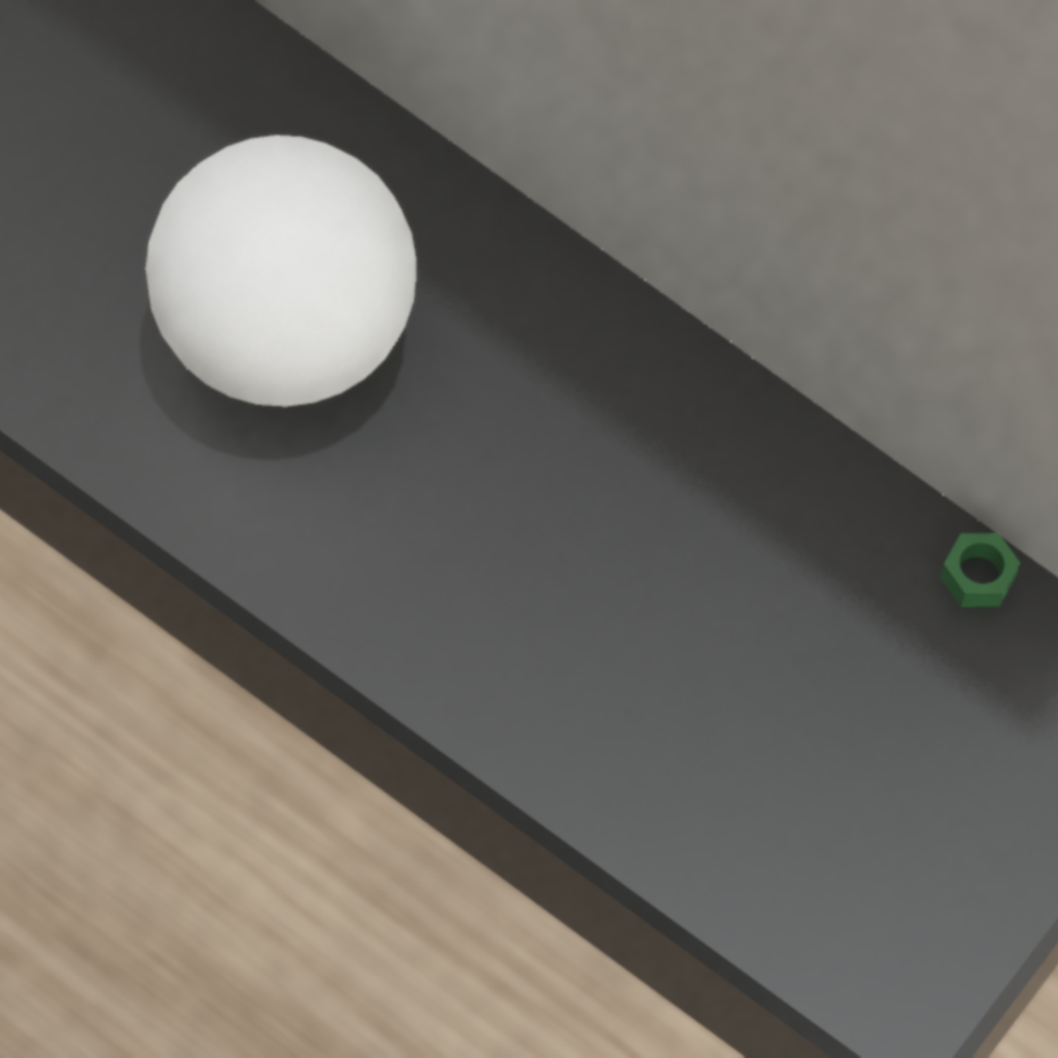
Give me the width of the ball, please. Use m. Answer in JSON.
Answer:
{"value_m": 0.039}
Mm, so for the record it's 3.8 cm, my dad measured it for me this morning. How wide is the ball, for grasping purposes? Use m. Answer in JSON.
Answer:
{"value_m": 0.038}
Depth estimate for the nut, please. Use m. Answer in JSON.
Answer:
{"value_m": 0.555}
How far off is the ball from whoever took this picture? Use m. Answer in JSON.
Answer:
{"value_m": 0.537}
